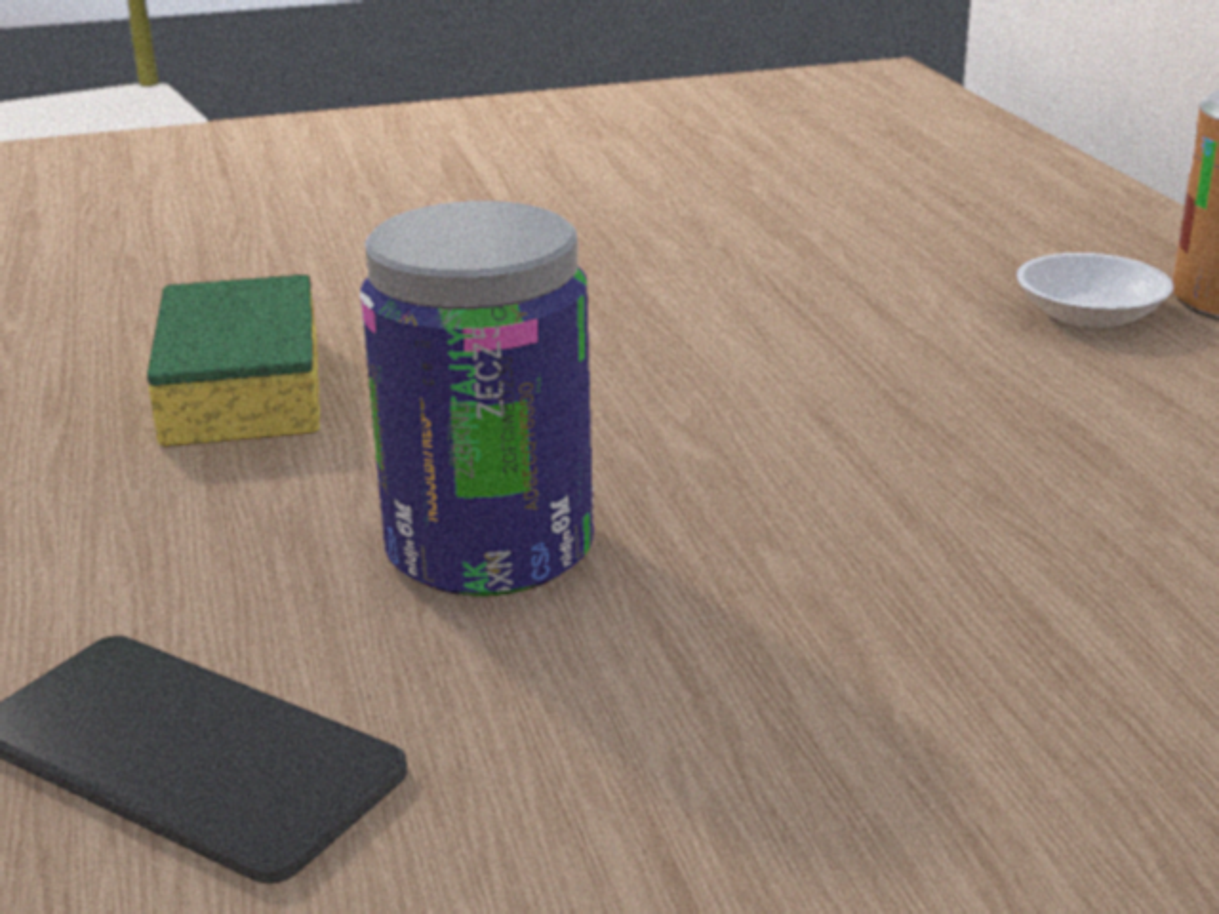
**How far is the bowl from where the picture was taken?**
about 88.5 centimeters

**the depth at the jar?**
about 58.3 centimeters

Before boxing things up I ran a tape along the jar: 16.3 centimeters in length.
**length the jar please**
16.3 centimeters

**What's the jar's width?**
about 8.9 centimeters

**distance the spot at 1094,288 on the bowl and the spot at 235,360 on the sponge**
about 50 centimeters

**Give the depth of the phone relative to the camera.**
about 57.7 centimeters

